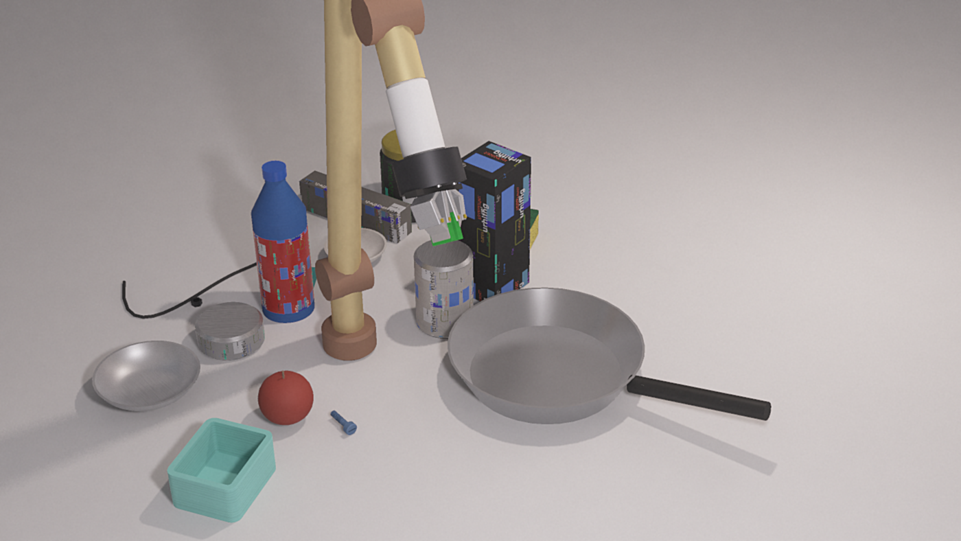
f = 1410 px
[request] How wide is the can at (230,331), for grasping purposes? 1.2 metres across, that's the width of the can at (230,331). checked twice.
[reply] About 0.08 metres, going by the photo. Is 1.2 metres a typo?
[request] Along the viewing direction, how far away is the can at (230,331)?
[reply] 1.76 metres.
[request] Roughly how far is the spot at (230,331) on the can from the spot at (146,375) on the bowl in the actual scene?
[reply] 0.11 metres.
